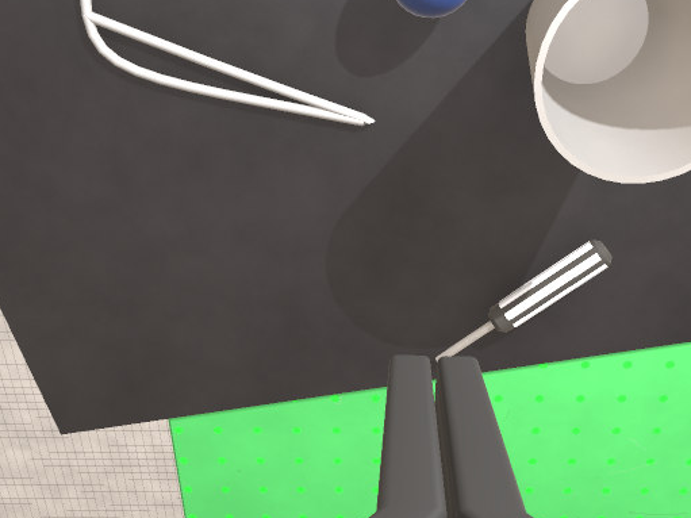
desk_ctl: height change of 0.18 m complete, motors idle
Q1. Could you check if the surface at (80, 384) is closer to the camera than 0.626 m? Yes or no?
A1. yes

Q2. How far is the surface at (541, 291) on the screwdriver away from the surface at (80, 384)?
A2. ~0.302 m

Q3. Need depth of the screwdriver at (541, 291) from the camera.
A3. ~0.437 m

